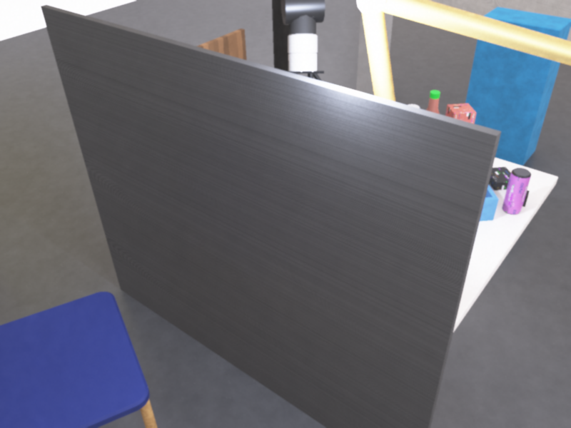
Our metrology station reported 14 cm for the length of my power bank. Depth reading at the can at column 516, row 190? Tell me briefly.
Estimated at 153 cm.
